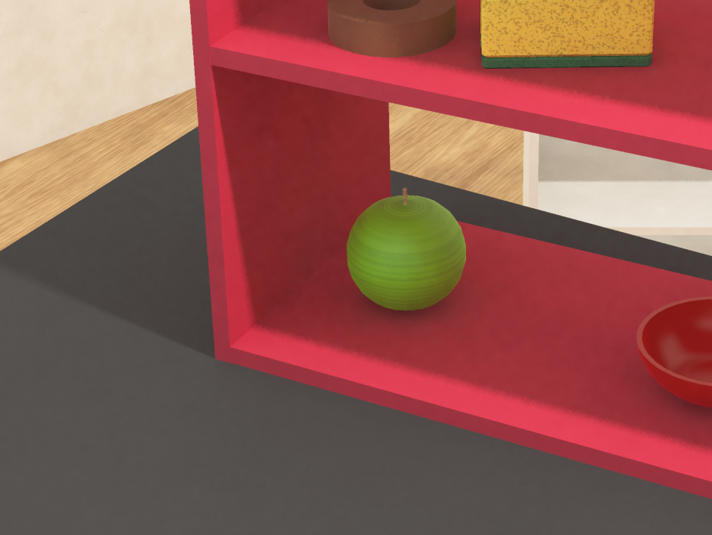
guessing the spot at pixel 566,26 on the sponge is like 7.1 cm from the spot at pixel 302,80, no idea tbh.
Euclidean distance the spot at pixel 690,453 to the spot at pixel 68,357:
37.7 cm.
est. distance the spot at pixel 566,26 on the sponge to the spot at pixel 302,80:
14.4 cm.
